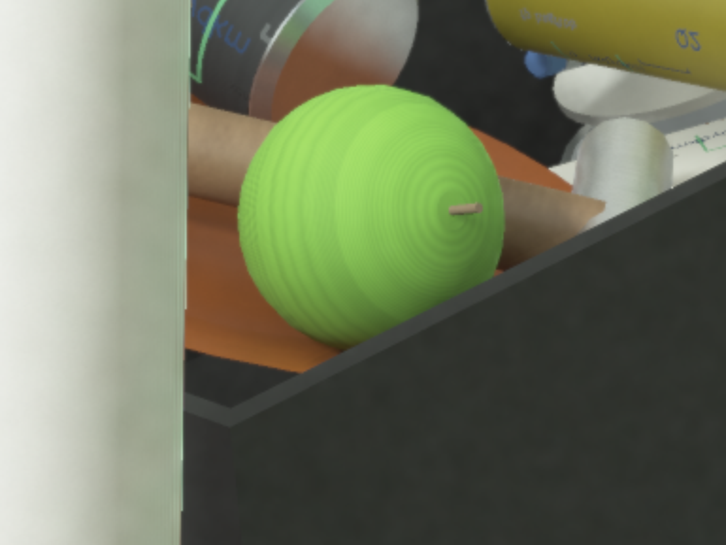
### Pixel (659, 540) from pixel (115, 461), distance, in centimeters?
It's about 25.1 cm.

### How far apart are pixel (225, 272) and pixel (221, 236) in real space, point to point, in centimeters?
Approximately 2.5 cm.

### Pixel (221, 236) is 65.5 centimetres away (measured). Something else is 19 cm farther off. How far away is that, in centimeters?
It works out to 84.5 cm.

